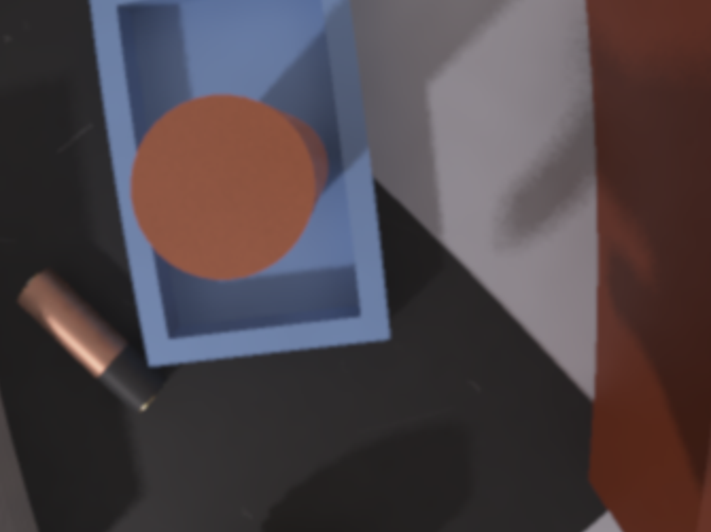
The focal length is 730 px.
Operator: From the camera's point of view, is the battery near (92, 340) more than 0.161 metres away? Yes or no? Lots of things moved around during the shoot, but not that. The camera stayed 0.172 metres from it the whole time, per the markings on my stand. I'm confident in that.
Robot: yes
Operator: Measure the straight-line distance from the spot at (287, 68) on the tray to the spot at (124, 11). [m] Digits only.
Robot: 0.042
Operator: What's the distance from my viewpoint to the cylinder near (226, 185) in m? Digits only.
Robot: 0.101
